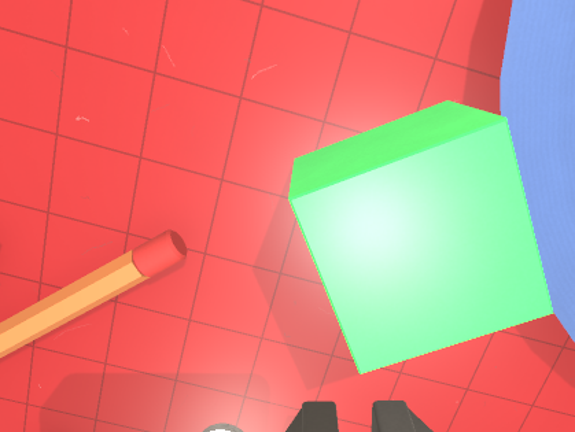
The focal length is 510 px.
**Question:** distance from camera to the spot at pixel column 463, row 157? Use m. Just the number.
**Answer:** 0.107

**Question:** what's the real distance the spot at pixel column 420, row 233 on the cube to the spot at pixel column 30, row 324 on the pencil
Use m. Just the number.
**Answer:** 0.13

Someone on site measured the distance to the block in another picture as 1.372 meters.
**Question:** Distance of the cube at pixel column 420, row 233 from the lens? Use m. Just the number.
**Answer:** 0.112

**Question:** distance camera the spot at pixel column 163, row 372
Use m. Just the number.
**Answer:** 0.182

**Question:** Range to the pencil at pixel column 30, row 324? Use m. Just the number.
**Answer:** 0.167

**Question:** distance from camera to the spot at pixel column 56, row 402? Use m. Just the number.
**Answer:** 0.188

